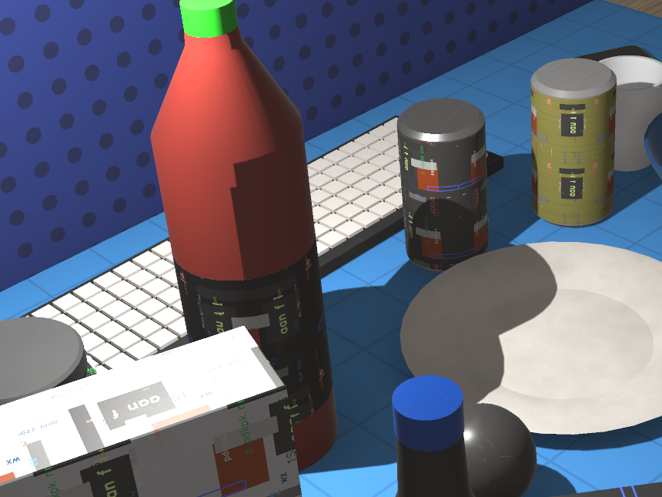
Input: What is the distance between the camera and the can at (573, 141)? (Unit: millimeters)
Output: 1051 millimetres.
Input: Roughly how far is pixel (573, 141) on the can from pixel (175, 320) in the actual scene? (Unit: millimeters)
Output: 334 millimetres.
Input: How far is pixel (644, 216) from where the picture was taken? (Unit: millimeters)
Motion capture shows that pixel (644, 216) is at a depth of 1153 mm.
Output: 1153 millimetres.
